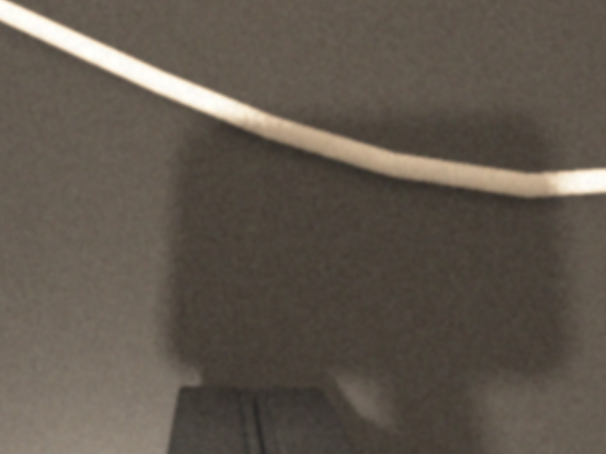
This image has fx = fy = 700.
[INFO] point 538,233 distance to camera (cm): 15
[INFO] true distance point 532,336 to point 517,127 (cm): 5
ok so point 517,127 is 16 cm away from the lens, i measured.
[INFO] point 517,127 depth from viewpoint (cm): 16
